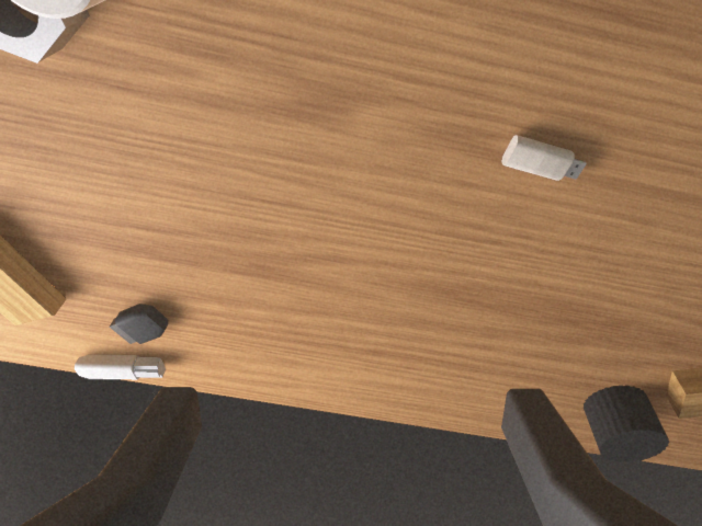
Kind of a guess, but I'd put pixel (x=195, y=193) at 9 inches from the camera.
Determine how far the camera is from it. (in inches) The camera is separated from pixel (x=195, y=193) by 8.4 inches.
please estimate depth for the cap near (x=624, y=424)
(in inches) The range from the camera to the cap near (x=624, y=424) is 10.7 inches.
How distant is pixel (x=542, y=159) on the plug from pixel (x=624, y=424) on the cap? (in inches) The direct distance between pixel (x=624, y=424) on the cap and pixel (x=542, y=159) on the plug works out to 7.1 inches.
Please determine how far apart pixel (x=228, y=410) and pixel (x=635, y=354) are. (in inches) Taking depth into account, pixel (x=228, y=410) and pixel (x=635, y=354) are 72.3 inches apart.
